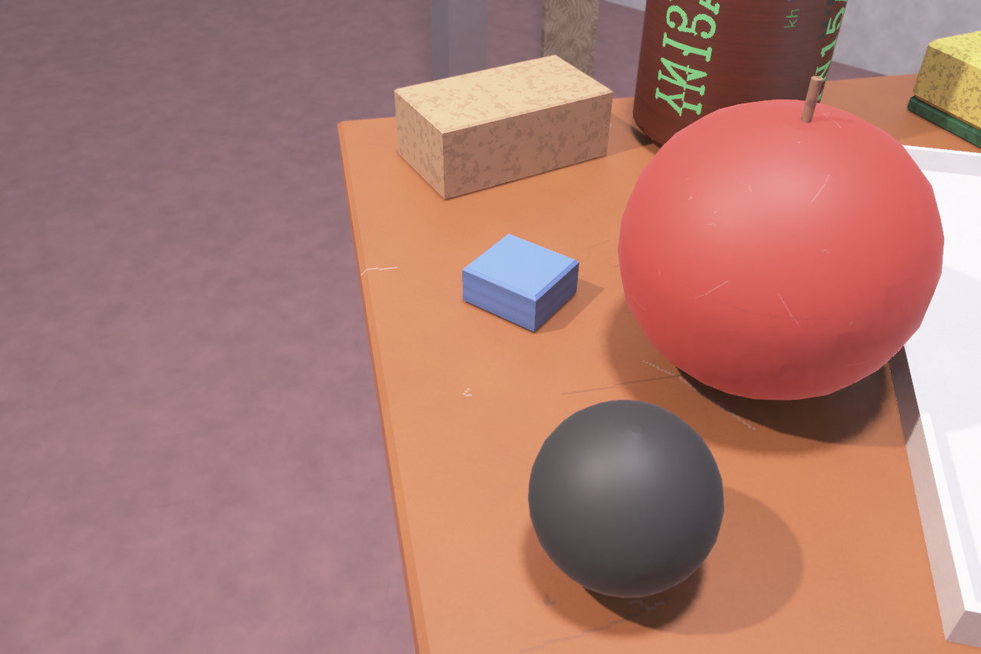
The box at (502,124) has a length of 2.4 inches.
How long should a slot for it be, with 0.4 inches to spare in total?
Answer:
2.8 inches
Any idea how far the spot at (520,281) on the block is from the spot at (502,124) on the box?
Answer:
2.3 inches
